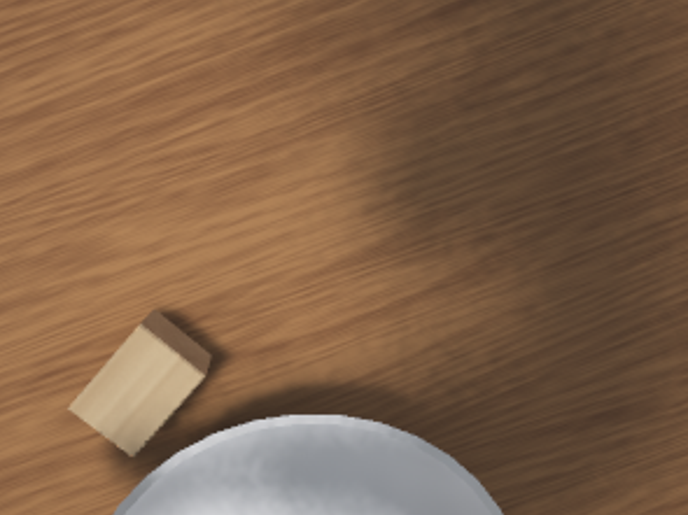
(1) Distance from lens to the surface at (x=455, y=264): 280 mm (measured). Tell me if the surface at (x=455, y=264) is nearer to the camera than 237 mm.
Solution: No.
